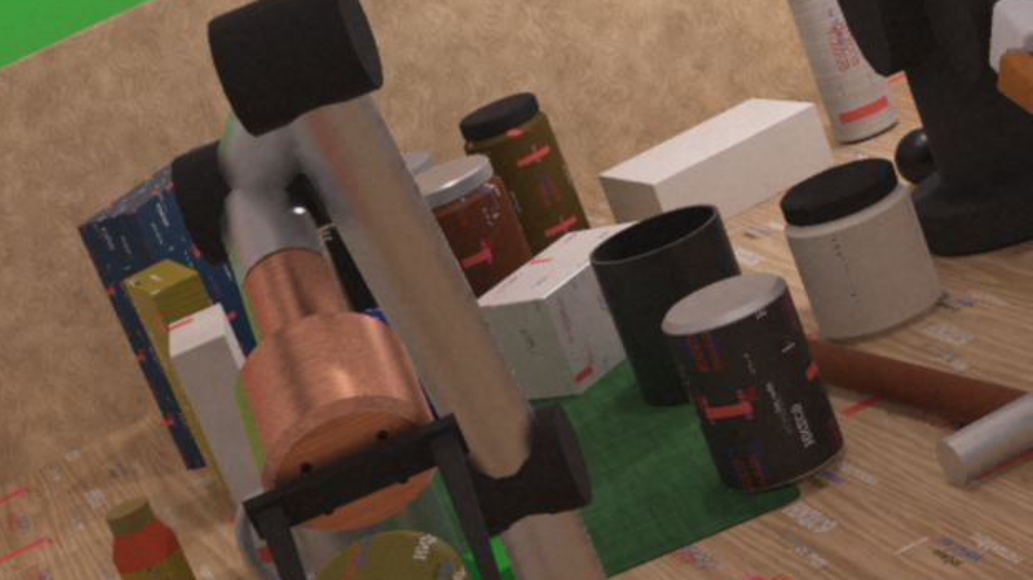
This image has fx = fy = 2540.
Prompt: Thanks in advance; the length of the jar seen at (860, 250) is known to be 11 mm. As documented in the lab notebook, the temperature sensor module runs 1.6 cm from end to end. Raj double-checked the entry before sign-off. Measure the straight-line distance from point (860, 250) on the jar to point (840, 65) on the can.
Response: 49 cm

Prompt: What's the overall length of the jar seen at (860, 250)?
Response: It looks closer to 11 cm, so I'd double-check that 11 mm.

